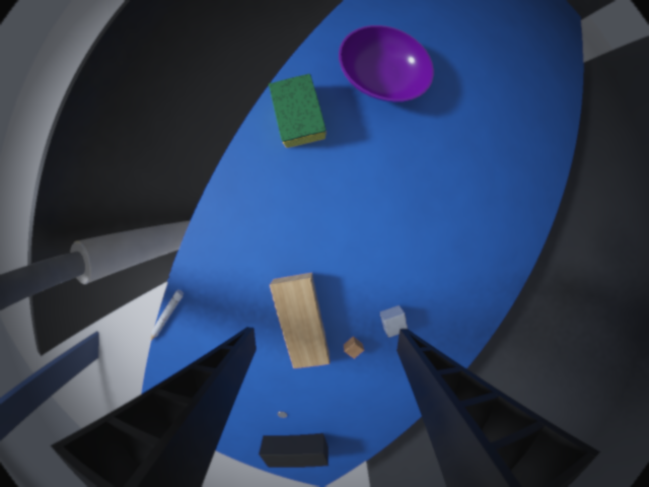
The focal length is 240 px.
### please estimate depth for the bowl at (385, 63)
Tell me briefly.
Somewhere near 11.1 in.

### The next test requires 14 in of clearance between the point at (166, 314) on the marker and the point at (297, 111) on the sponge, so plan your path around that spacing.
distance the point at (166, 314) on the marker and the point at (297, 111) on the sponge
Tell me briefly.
About 14.5 in, straight-line.

